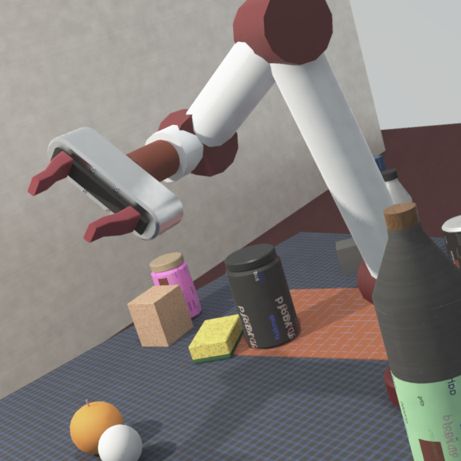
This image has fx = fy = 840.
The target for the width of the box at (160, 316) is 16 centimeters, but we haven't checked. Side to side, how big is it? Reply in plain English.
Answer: The width of the box at (160, 316) is 9.6 centimeters.
